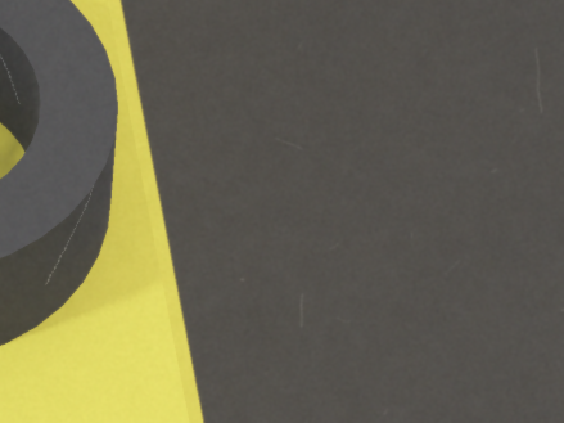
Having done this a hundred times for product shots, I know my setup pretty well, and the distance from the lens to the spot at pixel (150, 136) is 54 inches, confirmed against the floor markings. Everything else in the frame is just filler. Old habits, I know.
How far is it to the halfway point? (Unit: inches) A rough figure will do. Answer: 27 inches
